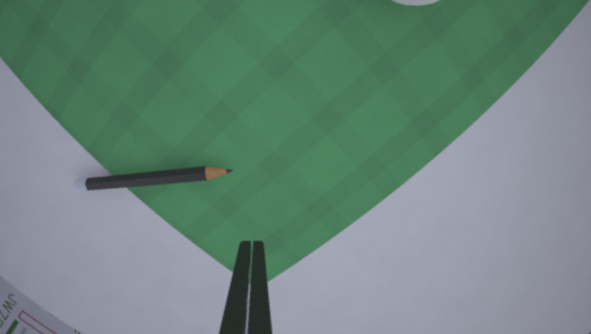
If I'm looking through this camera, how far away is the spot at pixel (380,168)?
16 cm
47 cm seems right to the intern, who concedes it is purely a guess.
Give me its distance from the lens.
16 cm
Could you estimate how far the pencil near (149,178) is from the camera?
15 cm
